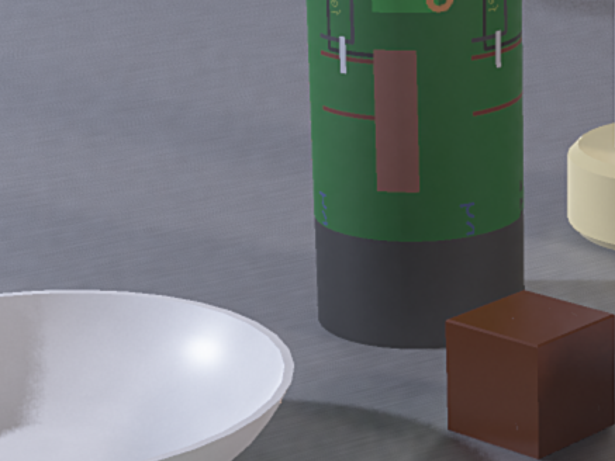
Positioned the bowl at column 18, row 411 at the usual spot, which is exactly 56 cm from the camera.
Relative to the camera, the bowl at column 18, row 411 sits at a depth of 56 cm.
